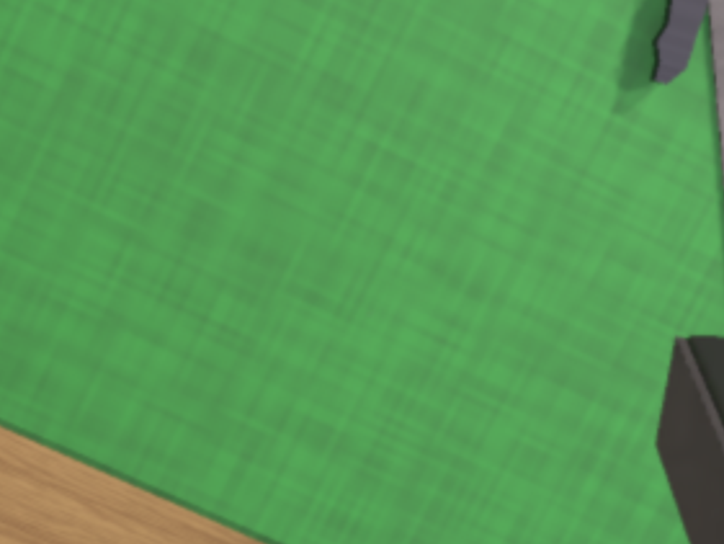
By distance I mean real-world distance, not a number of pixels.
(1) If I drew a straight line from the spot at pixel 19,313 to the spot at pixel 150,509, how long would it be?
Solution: 75.4cm
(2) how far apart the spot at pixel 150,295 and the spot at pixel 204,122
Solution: 2.7cm
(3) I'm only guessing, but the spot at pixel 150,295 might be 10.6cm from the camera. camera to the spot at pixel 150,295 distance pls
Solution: 18.7cm
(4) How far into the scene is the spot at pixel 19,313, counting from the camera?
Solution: 18.5cm
